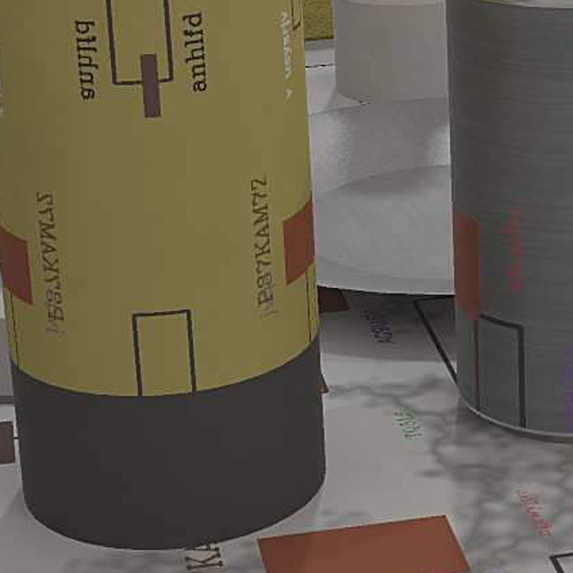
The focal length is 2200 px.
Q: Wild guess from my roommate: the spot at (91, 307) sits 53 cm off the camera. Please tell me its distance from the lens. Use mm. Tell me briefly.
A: It's roughly 508 millimeters from the lens.
